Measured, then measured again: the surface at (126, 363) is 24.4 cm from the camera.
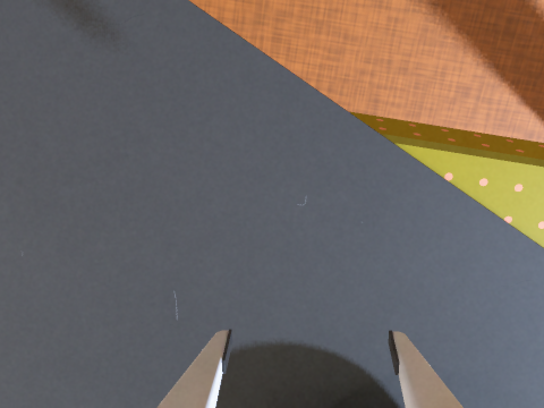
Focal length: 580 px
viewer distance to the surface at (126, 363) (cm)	24.4
